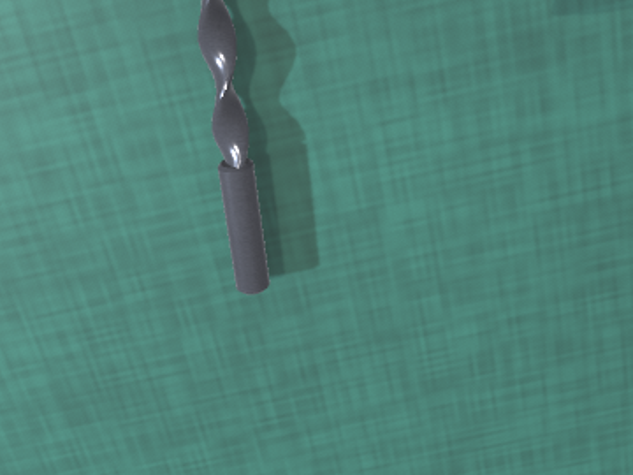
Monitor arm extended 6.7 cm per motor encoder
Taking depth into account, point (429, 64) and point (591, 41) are 4.2 cm apart.
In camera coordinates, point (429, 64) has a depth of 26.6 cm.
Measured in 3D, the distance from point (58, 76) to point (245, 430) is 12.4 cm.
